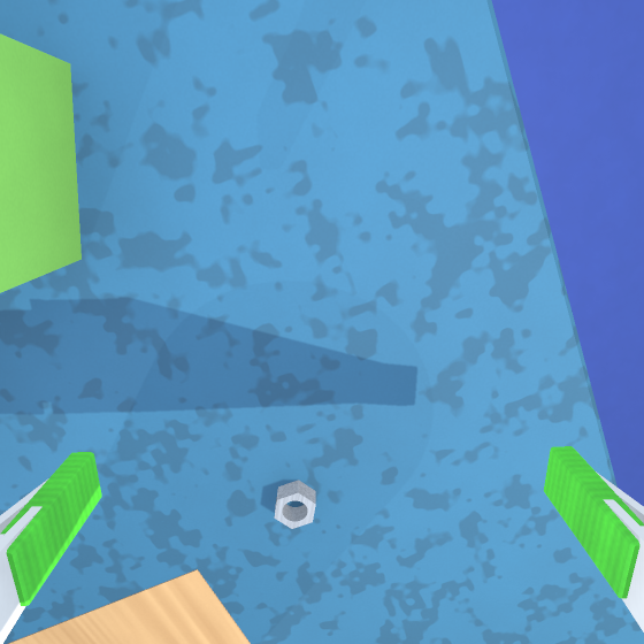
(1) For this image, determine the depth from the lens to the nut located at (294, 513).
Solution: approximately 6.2in
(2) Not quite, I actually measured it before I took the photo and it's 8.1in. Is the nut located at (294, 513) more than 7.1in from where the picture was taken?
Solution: yes
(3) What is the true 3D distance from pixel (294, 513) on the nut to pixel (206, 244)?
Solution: approximately 4.8in
